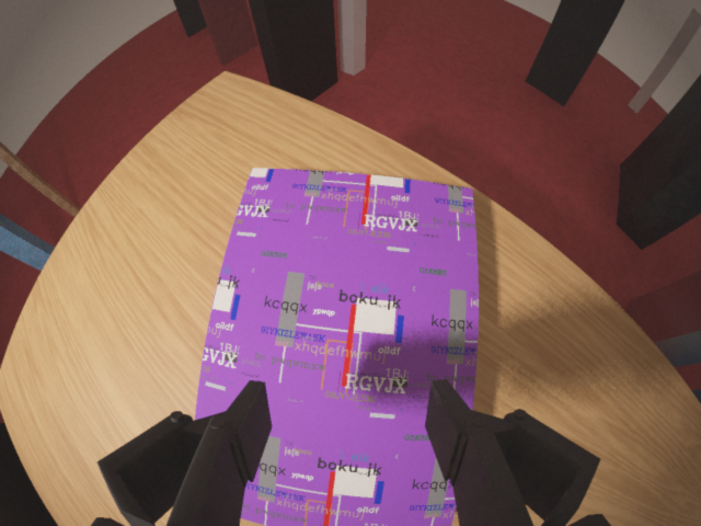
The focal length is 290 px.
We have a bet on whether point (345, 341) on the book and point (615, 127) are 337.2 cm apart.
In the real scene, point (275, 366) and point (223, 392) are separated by 3.6 cm, point to point.
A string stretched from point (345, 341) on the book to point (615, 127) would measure 267 cm.
